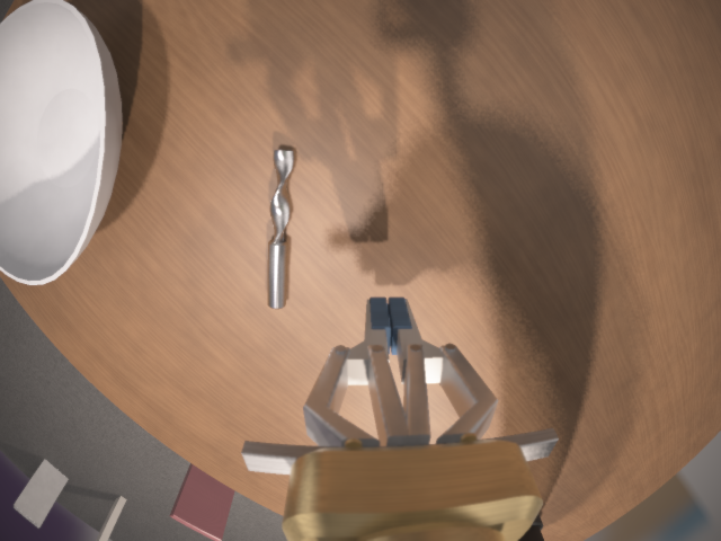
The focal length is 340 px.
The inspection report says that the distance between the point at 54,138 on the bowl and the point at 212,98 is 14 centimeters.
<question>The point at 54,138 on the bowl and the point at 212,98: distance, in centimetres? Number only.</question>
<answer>14</answer>
